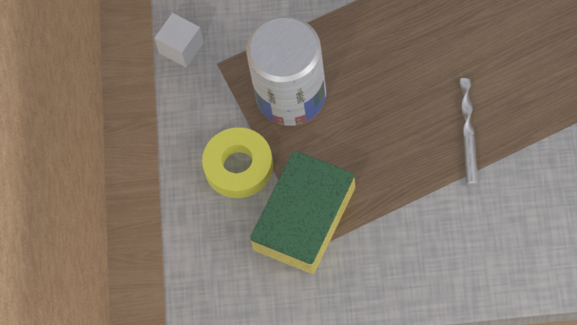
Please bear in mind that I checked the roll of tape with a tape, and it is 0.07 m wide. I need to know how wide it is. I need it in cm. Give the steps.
Physical size ≈ 7.0 cm (given)
No estimate is needed, so the answer is 7.0 cm.
